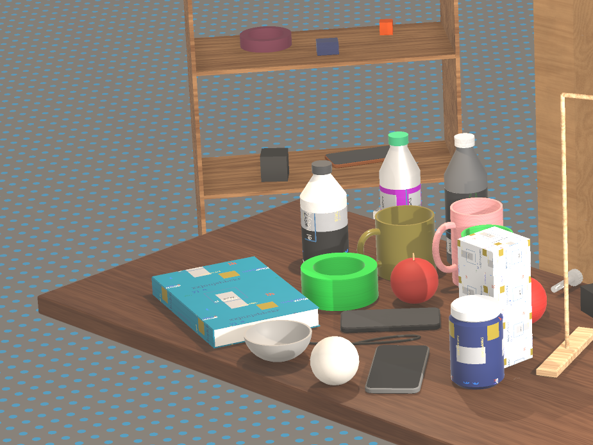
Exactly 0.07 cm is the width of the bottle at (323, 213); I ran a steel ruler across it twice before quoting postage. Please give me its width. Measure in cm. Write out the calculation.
0.07 cm can't be right, so I'll go by the picture.
Depth ≈ 465.9 cm
Edge pixels: (301, 211), (347, 209)
Size in pixels = √((347 − 301)² + (211 − 209)²) = 46 px
Focal length ≈ 3150 px
Actual size = depth × size in pixels ÷ focal length = 465.9 × 46 ÷ 3150 = 6.8 cm
